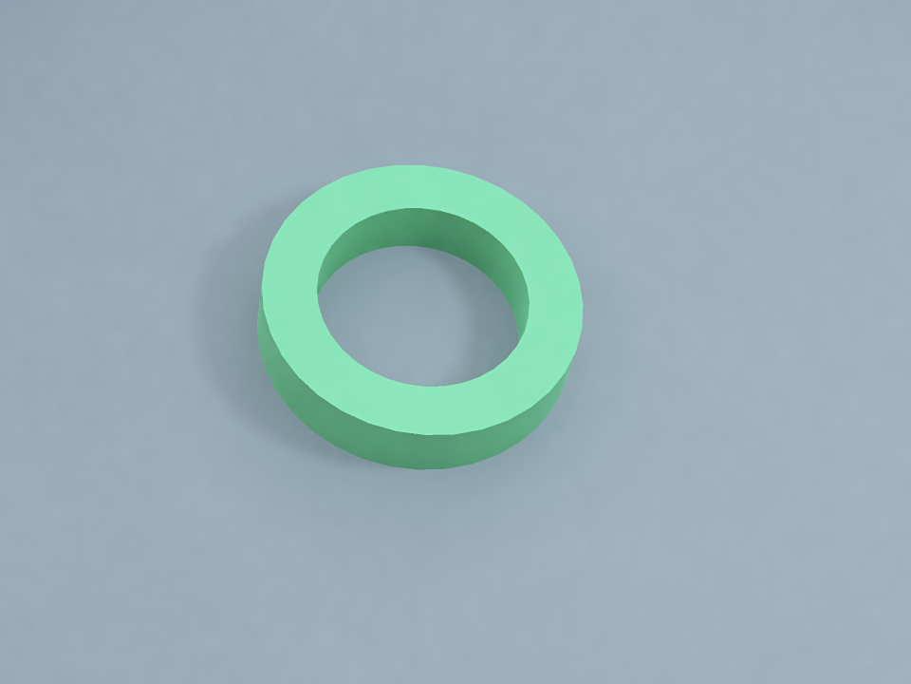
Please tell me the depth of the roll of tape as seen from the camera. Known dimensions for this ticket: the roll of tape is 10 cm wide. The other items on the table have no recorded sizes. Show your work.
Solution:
Real size = 10.0 cm (from the question)
Opposite edges: (260, 296), (578, 338)
Apparent size = √((578 - 260)² + (338 - 296)²) = 321 px
Focal length ≈ 2430 px
Depth = focal length · real size / apparent size = 2430 · 10.0 / 321 = 75.7 cm
